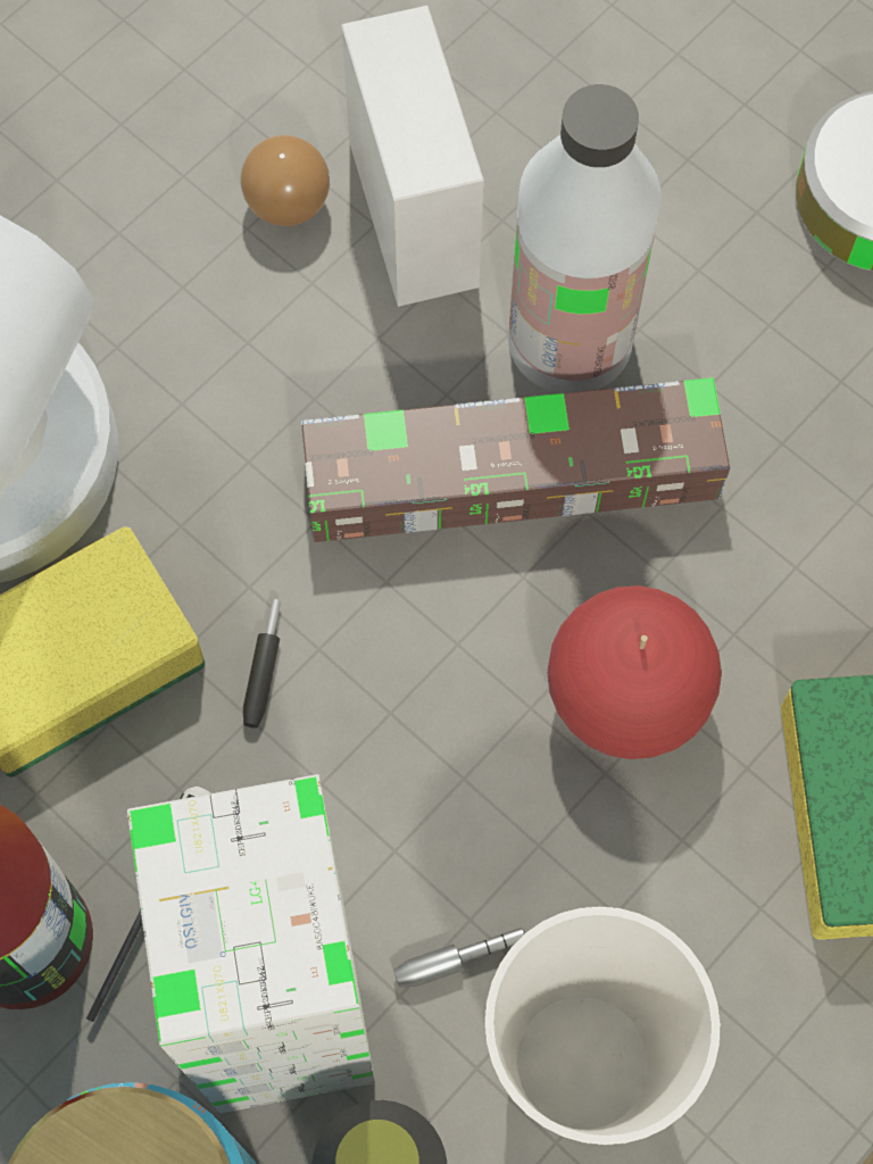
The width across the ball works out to 4.2 cm.
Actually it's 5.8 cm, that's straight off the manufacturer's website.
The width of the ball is 5.8 cm.
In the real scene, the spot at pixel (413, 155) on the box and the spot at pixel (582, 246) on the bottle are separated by 14.4 cm, point to point.
